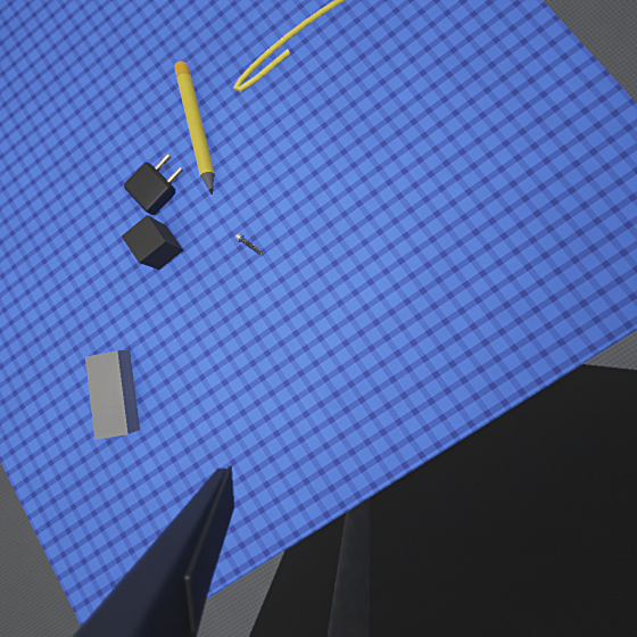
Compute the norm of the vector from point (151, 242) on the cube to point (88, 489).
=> 243 mm
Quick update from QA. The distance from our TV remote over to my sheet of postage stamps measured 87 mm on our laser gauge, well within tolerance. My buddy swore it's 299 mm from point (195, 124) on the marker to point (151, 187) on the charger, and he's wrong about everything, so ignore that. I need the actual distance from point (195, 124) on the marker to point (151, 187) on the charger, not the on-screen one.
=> 71 mm
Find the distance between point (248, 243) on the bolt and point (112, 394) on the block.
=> 185 mm
